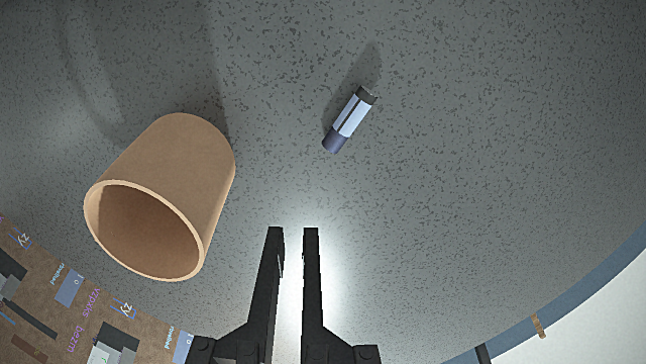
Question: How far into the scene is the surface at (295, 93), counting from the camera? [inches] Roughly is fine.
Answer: 8

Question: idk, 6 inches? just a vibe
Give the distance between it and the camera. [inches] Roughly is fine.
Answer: 8

